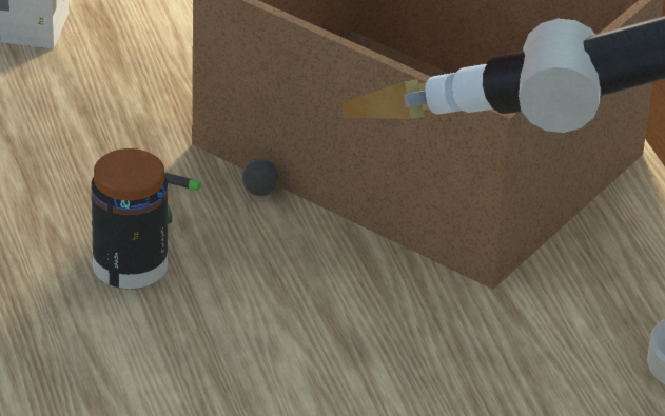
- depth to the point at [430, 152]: 2.8 meters.
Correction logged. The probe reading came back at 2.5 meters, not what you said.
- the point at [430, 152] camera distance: 2.5 meters.
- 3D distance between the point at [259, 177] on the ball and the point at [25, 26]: 0.3 meters.
